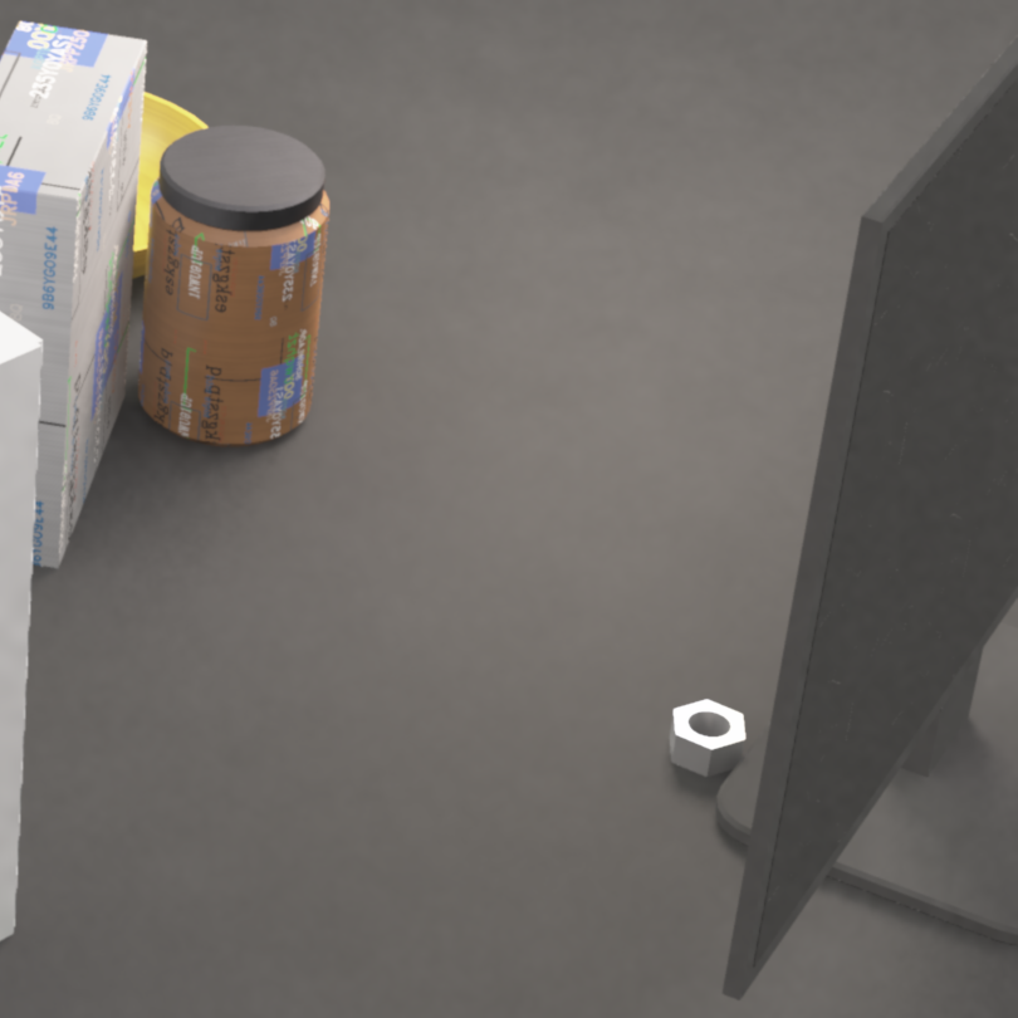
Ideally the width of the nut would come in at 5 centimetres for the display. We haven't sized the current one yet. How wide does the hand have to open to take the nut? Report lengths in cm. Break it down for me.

Distance ≈ 194.8 cm
Opposite edges: (670, 738), (744, 738)
Size in pixels = 744 − 670 = 74 px
Focal length ≈ 4210 px
Physical size = distance × size in pixels ÷ focal length = 194.8 × 74 ÷ 4210 = 3.4 cm
